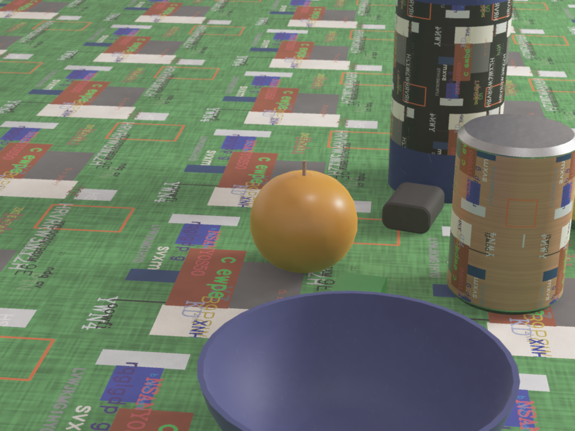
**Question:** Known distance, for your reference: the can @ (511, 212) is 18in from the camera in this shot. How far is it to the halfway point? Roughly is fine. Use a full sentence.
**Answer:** That would be 9in.

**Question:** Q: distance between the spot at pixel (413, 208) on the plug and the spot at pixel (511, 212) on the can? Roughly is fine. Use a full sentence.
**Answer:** The segment joining the spot at pixel (413, 208) on the plug and the spot at pixel (511, 212) on the can has a length of 4in.

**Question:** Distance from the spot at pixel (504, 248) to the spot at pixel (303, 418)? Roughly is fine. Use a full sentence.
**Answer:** From the spot at pixel (303, 418) to the spot at pixel (504, 248) it is 5in.

